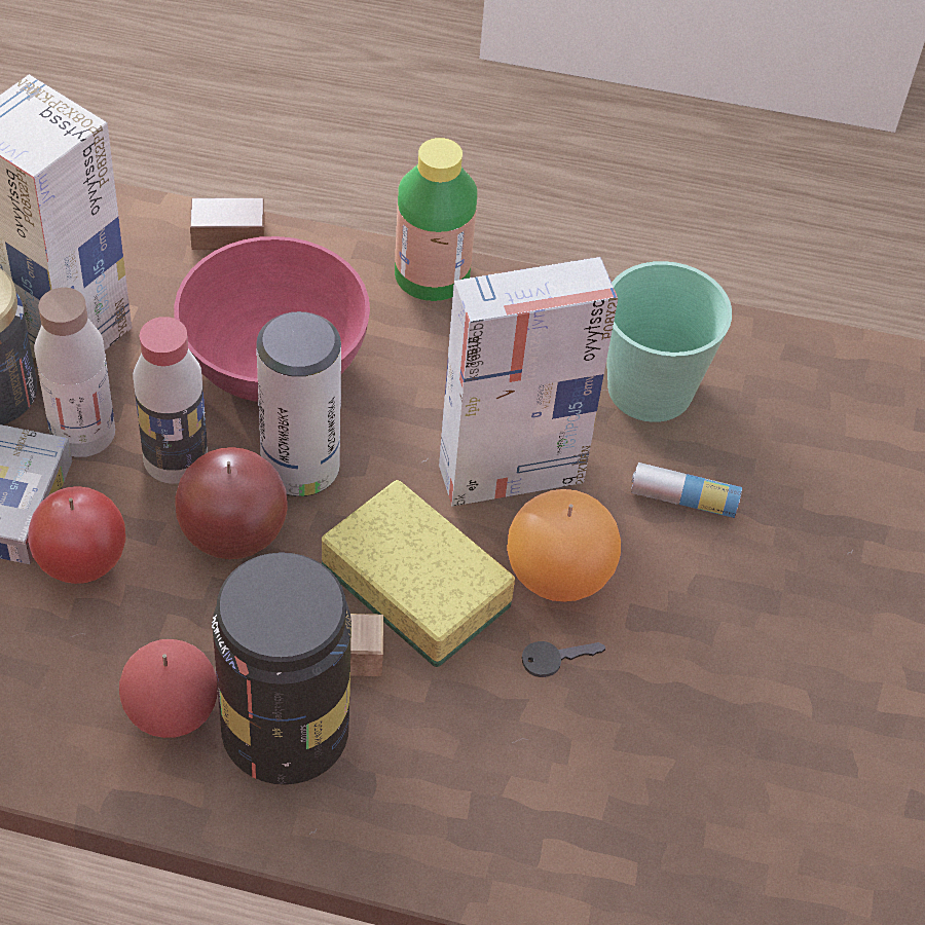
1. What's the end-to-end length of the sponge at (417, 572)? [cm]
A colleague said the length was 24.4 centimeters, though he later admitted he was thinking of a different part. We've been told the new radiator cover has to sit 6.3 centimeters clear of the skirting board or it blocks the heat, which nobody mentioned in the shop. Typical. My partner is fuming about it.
11.2 centimeters
